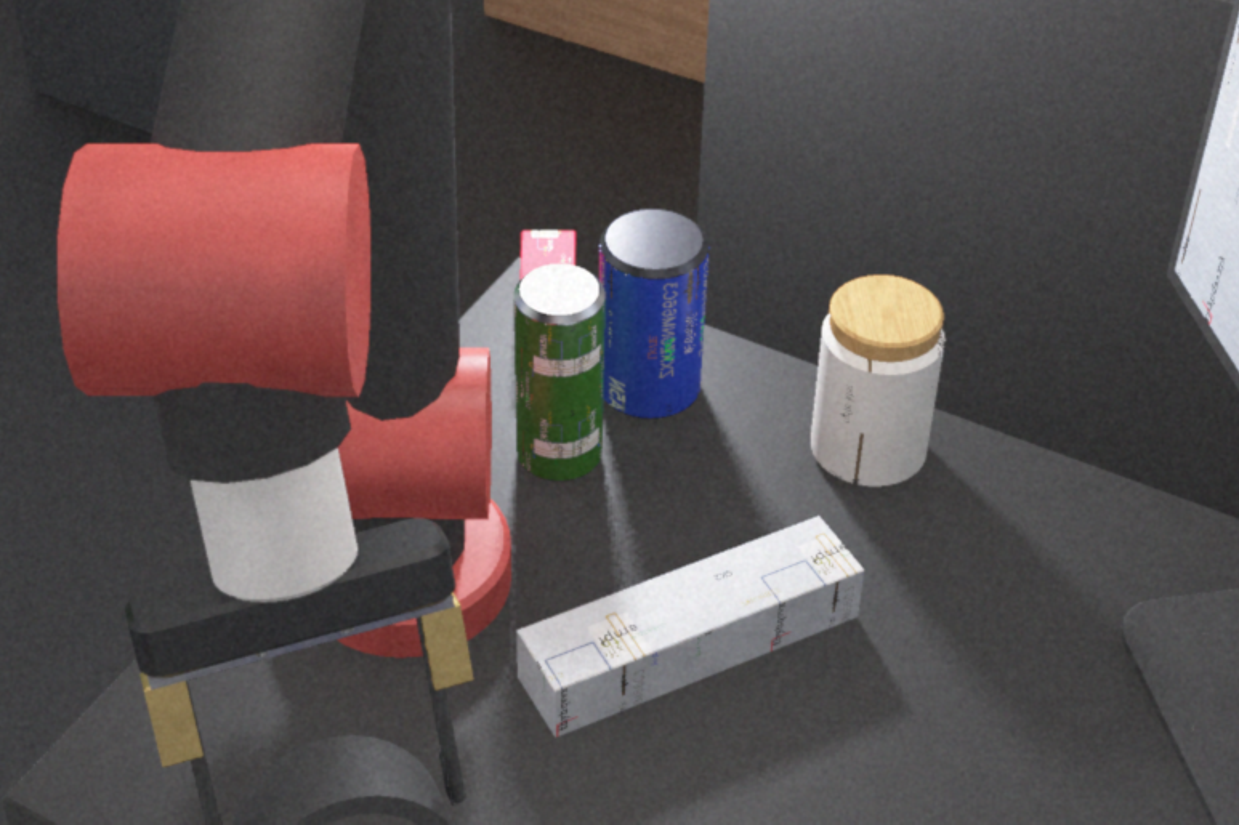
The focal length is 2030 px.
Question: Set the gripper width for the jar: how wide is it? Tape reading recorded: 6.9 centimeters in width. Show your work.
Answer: Physical size = 6.9 cm (your figure)
Answer: 6.9 cm
